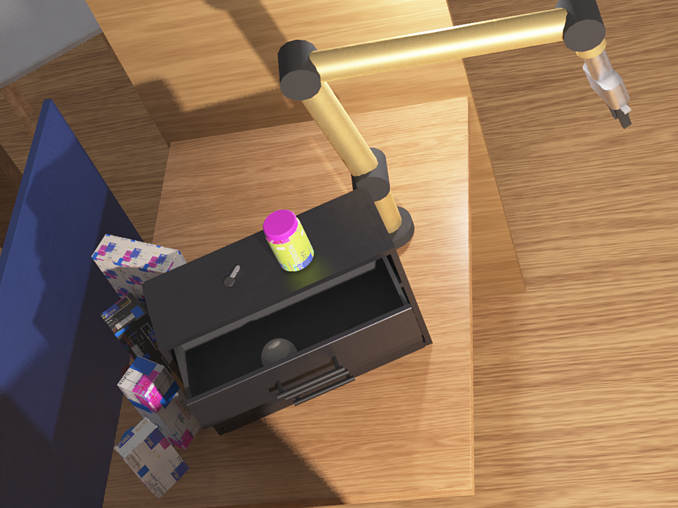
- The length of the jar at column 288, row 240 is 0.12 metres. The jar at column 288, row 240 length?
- 0.12 metres
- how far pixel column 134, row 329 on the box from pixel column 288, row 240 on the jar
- 0.48 metres
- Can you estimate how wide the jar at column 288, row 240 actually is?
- 0.07 metres
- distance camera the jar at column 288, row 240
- 2.26 metres
